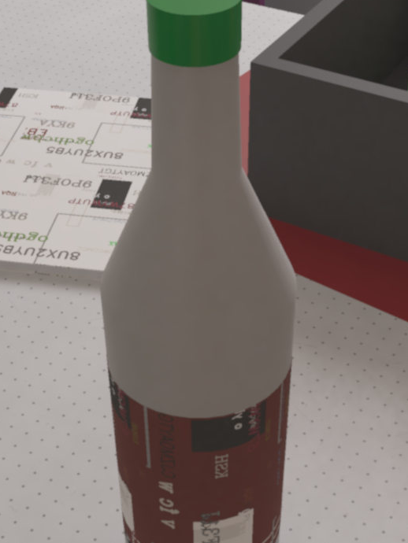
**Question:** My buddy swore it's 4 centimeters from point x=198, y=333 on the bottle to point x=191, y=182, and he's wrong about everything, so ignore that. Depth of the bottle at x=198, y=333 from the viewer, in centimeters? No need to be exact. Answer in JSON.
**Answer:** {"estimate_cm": 35}

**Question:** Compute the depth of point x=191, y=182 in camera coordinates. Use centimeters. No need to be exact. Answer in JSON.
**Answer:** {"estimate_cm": 34}

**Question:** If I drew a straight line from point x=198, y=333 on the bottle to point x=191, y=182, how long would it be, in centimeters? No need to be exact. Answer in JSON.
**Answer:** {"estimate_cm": 5}

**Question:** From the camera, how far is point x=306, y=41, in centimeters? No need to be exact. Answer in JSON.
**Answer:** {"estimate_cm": 71}

